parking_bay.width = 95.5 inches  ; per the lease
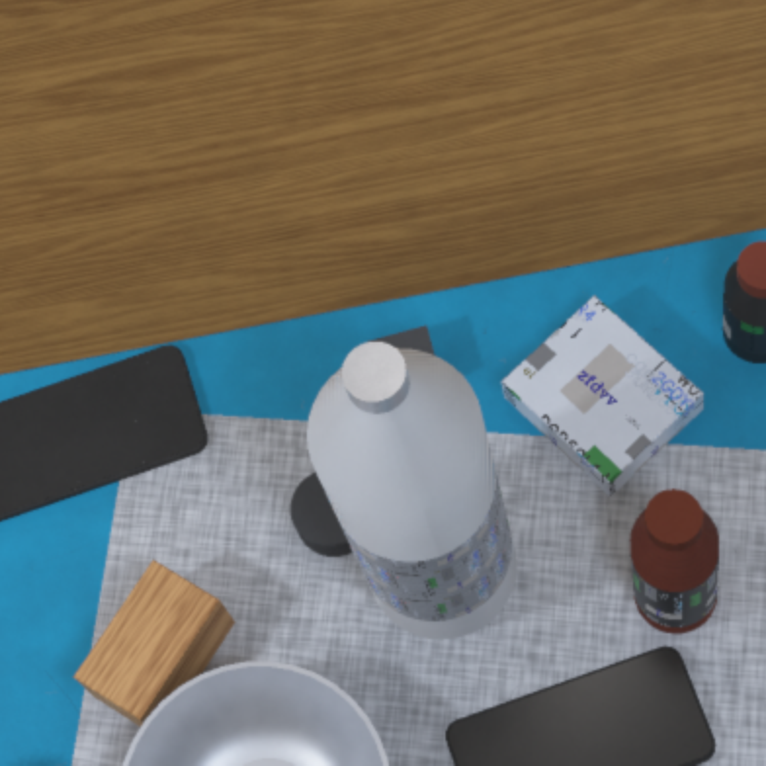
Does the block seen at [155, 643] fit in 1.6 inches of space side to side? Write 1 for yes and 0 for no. 0
